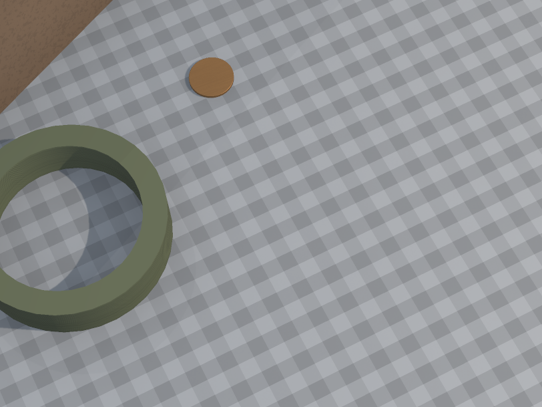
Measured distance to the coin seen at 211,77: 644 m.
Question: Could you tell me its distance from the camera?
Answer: 644 m can't be right. It looks like about 644 millimeters.

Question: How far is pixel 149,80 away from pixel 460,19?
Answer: My estimate is 169 millimeters.

